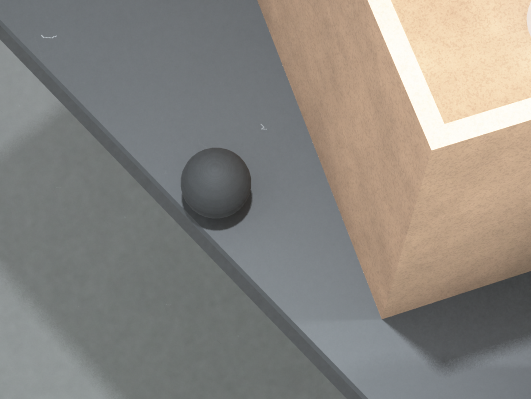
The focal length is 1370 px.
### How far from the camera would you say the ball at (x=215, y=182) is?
75.2 cm.

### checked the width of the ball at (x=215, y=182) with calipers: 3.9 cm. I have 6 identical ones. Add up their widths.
23.4 cm.

